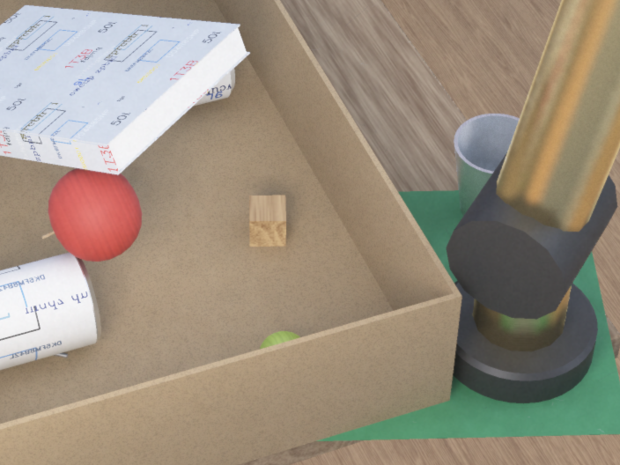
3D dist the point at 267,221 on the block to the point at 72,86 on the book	0.2 m
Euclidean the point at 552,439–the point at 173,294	1.19 m
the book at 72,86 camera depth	1.49 m
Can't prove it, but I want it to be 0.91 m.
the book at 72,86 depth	1.49 m
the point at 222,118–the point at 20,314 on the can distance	0.34 m
